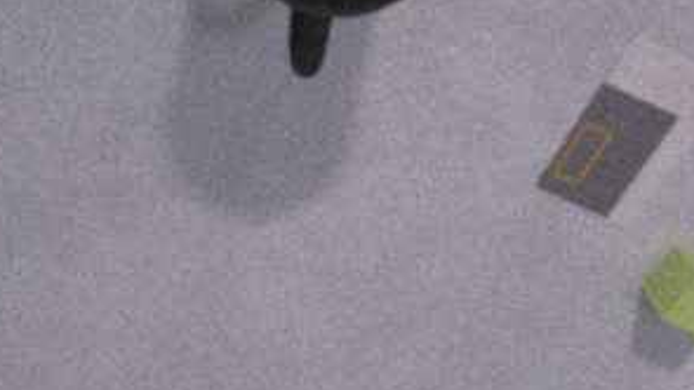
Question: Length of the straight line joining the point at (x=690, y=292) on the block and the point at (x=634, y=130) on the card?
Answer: about 8.2 centimeters

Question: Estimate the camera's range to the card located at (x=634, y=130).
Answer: about 46.9 centimeters

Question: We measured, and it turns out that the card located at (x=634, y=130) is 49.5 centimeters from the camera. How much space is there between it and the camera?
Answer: 49.5 centimeters

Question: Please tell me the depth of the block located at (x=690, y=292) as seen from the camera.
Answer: about 51 centimeters

